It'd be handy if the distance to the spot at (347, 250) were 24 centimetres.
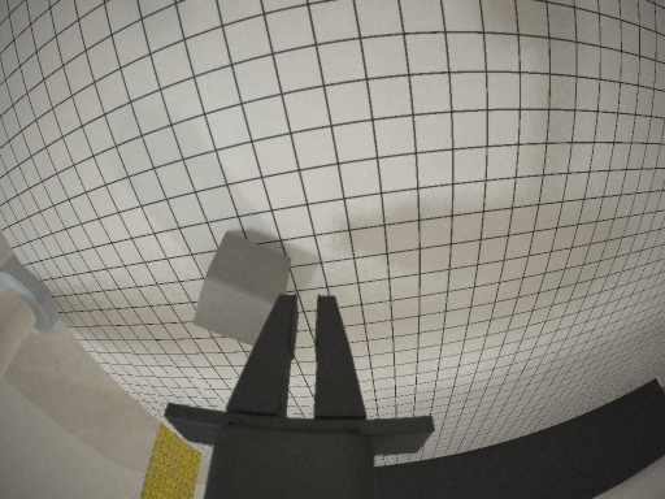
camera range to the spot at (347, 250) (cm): 20
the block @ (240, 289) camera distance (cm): 16
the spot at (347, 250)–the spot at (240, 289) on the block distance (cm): 7
